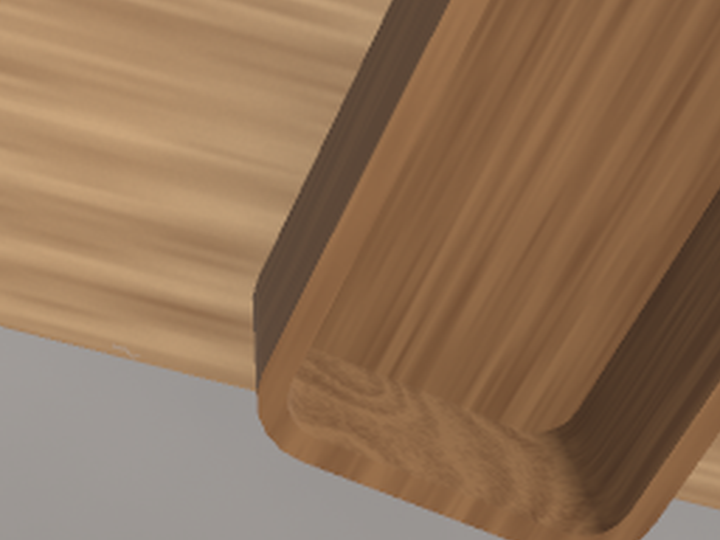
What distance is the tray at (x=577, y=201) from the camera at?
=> about 8.5 inches
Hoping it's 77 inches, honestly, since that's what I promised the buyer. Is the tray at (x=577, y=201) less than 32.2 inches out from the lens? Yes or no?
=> yes
